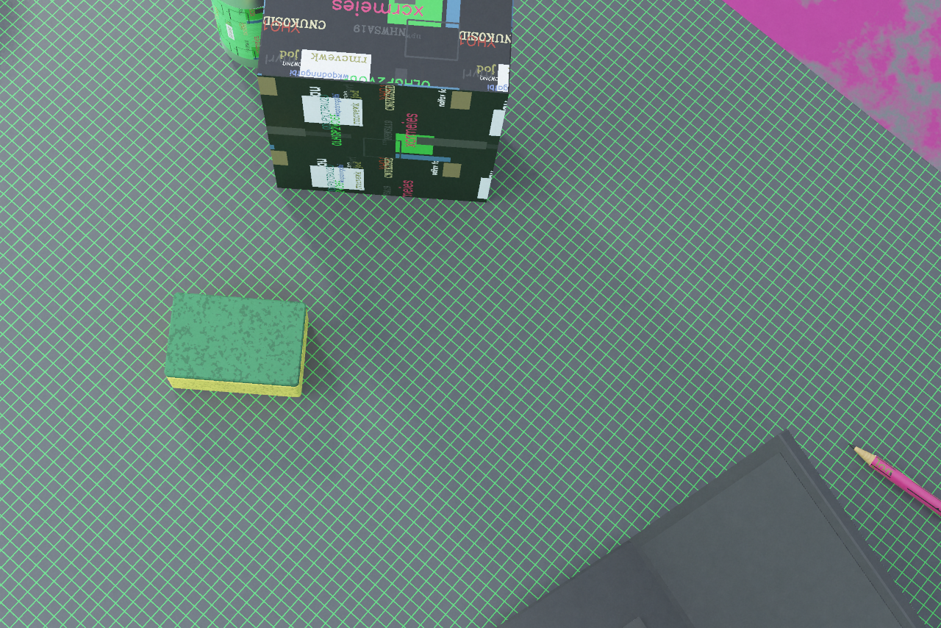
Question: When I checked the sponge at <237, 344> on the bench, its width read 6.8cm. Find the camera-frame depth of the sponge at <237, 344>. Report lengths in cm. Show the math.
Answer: Real size ~ 6.8 cm (your figure)
Opposite edges: (232, 392), (240, 297)
Apparent size = sqrt((240 - 232)**2 + (392 - 297)**2) = 95 px
Focal length ~ 1510 px
Depth = focal length * real size / apparent size = 1510 * 6.8 / 95 = 108.1 cm
